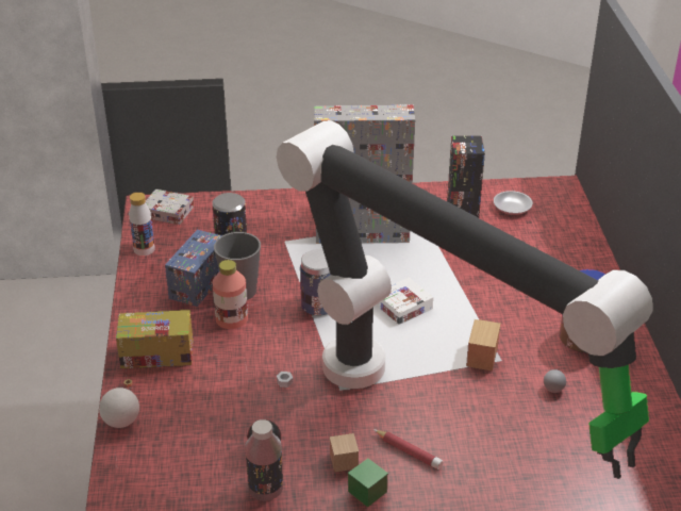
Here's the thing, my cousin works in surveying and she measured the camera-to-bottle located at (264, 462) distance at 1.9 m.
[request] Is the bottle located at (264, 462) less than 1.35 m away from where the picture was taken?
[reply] Nope
